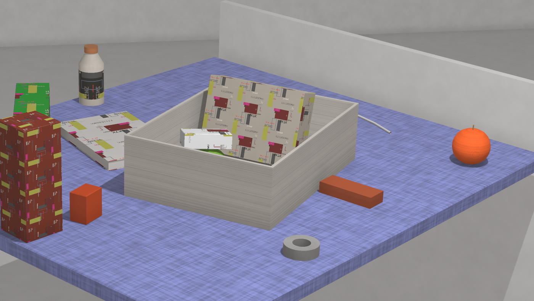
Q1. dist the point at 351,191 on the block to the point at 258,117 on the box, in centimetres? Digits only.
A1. 26

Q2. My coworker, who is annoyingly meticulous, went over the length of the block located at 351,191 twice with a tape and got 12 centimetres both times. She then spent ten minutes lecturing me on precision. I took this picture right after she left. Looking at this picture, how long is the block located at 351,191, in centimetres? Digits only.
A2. 12

